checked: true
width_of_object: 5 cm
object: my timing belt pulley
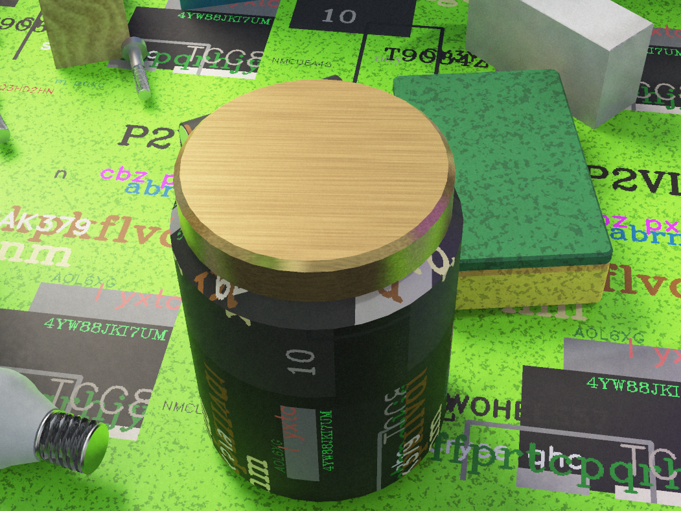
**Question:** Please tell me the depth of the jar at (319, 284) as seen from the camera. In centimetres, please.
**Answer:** Its depth is about 27 cm.

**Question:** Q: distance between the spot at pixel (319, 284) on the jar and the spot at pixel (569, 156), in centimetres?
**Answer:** They're about 18 cm apart.

